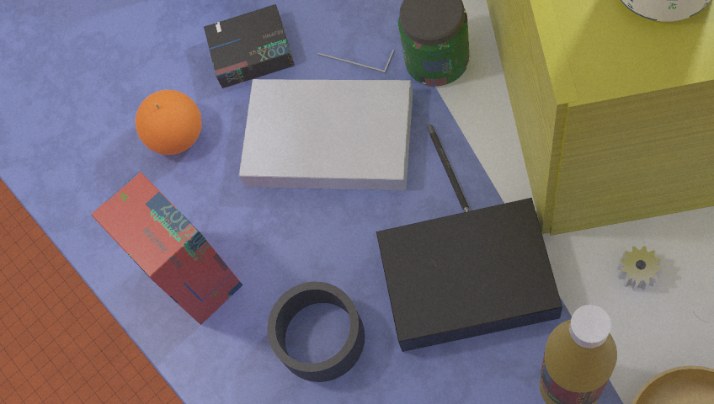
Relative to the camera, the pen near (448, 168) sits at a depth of 1.042 m.
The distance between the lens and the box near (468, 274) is 0.956 m.
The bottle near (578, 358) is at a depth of 0.776 m.
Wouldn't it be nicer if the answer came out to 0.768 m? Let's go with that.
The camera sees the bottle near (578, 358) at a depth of 0.776 m.
